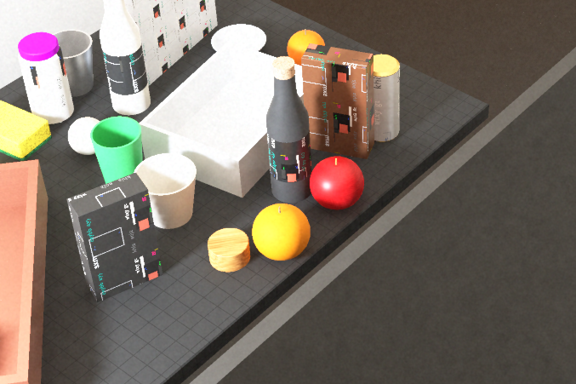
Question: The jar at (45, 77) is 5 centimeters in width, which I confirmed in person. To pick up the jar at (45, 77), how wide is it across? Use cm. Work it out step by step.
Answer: True span = 5.0 cm (as stated)
There's nothing to calculate: the width is 5.0 cm.
